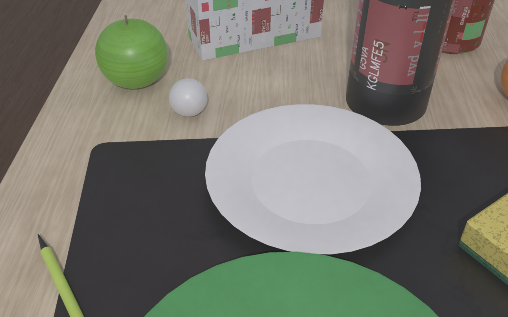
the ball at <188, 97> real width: 38mm
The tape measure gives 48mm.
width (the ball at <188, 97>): 48mm
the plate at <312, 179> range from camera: 652mm
